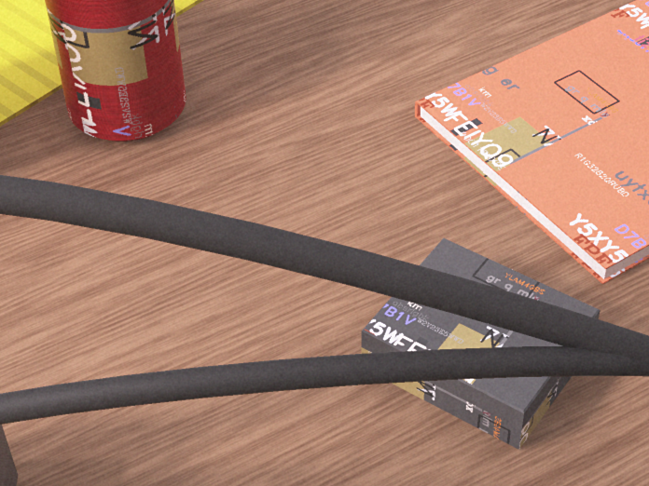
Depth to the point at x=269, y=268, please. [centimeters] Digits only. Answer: 67.9
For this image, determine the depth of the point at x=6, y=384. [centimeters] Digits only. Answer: 63.1
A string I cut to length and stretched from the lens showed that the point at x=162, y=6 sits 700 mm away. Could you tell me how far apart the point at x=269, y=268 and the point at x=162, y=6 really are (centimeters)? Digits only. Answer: 14.8
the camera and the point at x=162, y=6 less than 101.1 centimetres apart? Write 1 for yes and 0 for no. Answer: 1
